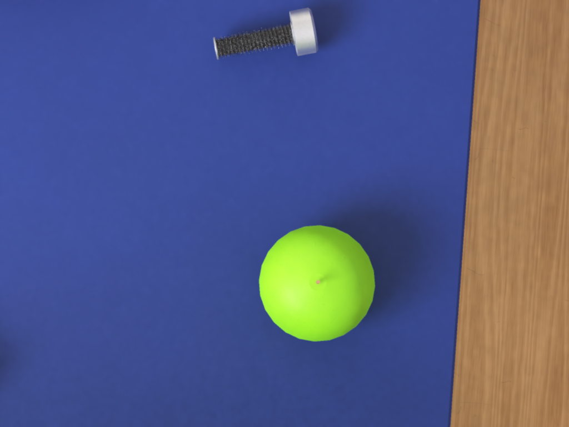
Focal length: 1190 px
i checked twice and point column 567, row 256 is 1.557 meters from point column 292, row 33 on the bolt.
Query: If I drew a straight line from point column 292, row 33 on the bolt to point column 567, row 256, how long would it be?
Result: 1.557 meters.
